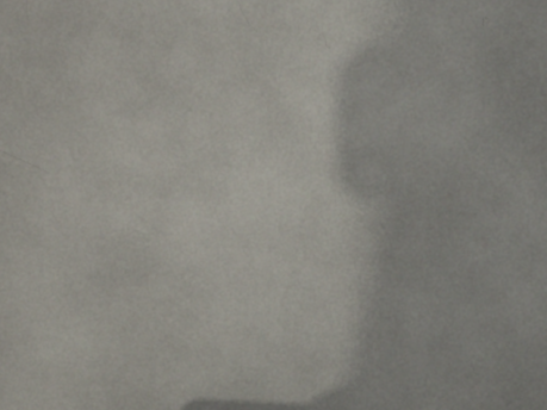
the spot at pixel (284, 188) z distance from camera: 0.171 m
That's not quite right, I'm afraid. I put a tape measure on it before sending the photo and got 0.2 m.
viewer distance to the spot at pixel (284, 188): 0.2 m
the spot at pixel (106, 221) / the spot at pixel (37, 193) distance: 0.03 m
